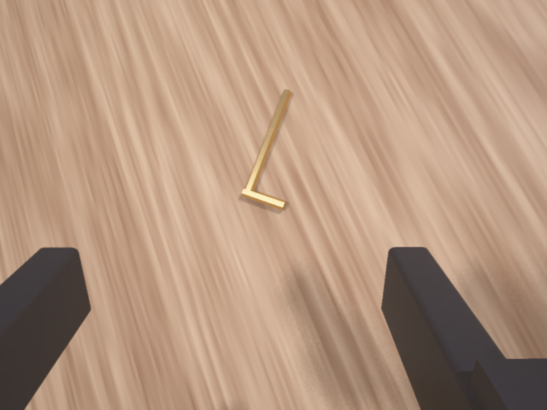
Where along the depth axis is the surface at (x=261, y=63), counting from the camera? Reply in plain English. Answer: That's 269 millimeters.
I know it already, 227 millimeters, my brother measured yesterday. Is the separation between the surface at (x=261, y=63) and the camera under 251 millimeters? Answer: Yes
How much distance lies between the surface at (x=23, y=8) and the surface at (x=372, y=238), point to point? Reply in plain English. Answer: I get 279 millimeters.
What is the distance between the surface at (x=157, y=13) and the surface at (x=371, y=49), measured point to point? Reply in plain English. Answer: I get 134 millimeters.
